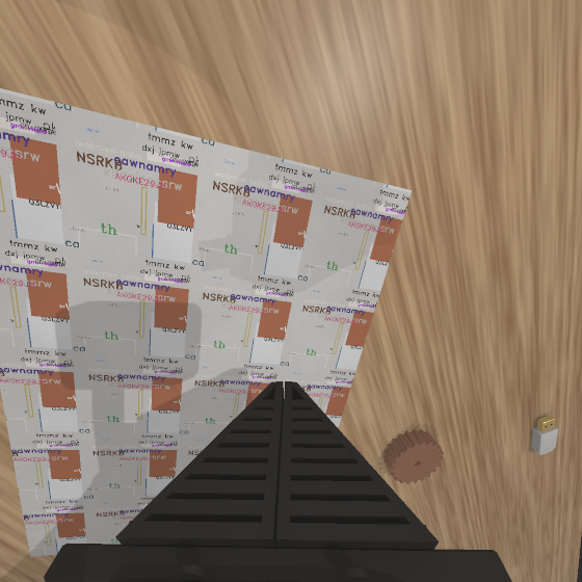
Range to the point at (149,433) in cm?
16.3 cm

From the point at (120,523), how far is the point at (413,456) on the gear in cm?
22.8 cm

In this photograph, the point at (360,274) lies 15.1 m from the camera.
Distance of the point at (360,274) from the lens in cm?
Roughly 15.1 cm. The 15.1 m figure must have the wrong number or unit.

